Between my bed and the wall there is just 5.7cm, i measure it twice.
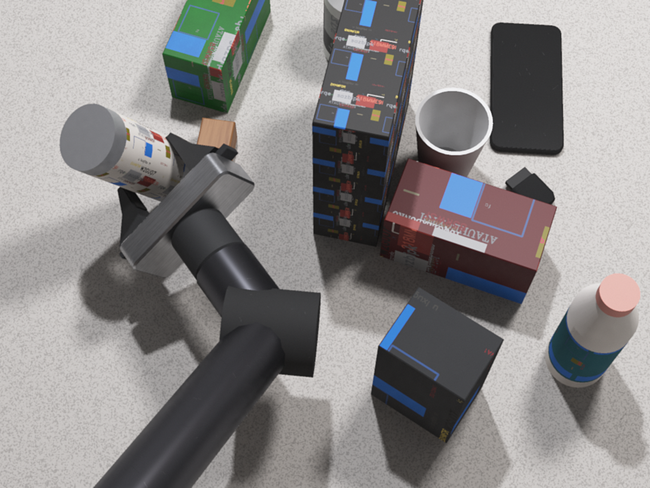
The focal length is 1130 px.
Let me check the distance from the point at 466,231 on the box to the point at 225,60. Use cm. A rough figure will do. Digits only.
27

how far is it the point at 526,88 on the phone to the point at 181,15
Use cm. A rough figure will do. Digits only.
33

